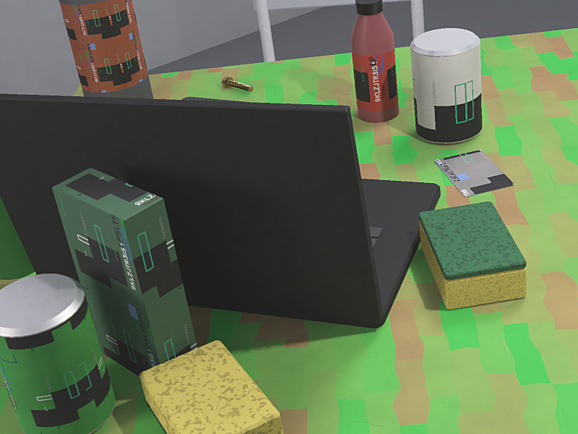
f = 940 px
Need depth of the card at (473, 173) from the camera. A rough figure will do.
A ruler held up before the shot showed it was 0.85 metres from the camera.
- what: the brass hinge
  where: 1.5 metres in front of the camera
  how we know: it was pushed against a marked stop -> 0.85 metres
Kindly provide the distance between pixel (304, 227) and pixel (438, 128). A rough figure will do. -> roughly 0.31 metres
